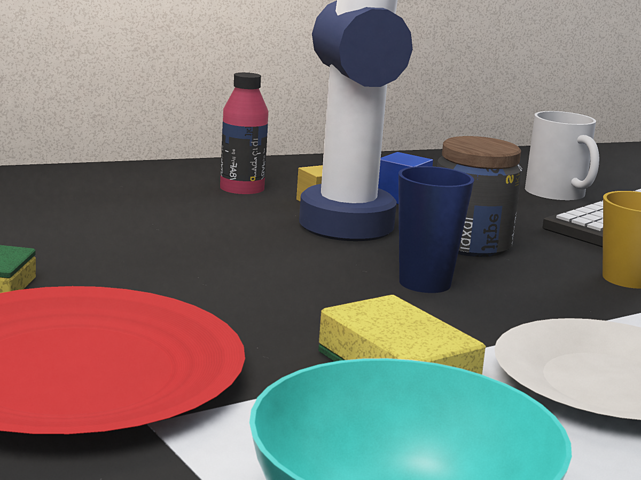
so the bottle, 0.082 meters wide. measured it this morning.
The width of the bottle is 0.082 meters.
